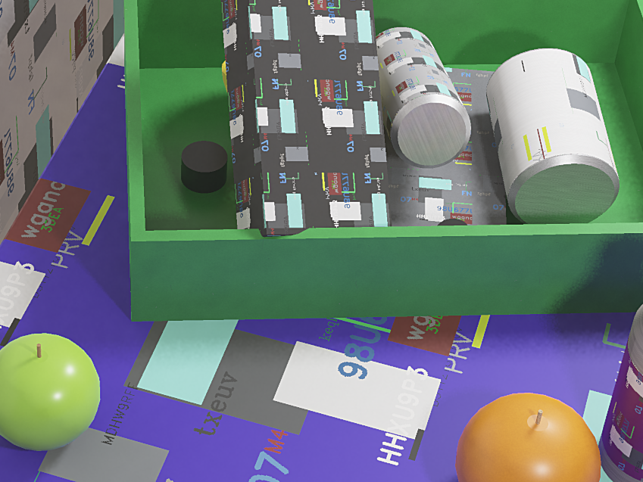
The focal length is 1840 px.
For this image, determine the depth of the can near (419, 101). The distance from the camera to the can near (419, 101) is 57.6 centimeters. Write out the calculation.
Distance ~ 57.6 cm (from the question)
Answer: 57.6 cm
